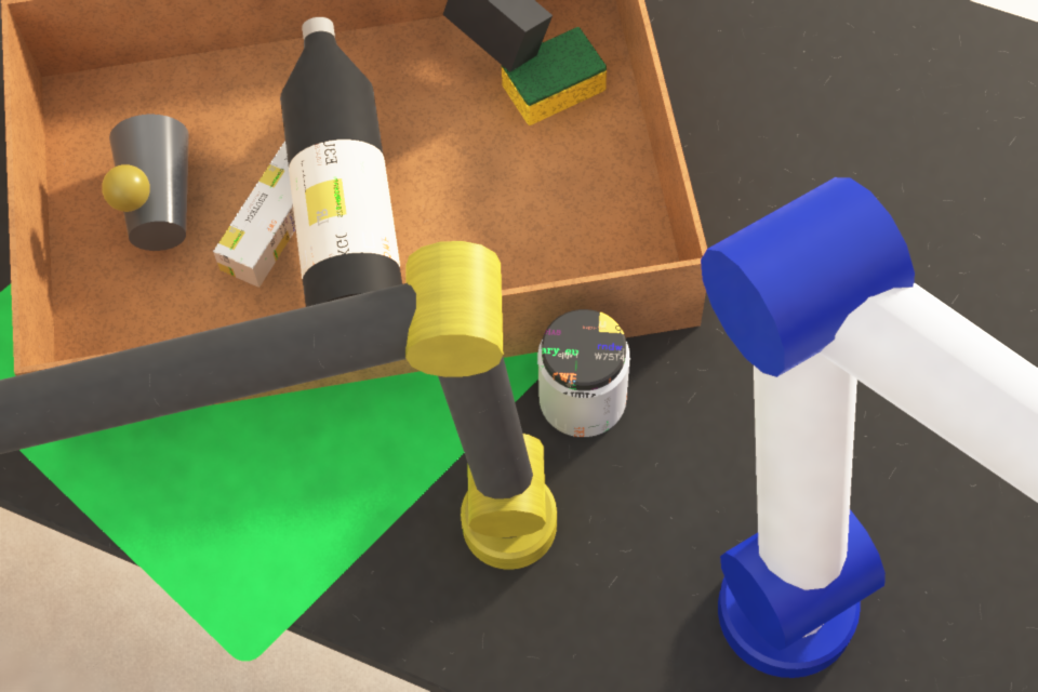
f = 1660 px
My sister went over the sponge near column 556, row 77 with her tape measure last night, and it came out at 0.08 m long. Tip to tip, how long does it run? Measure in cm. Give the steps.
Real span = 8.0 cm (from the question)
Answer: 8.0 cm
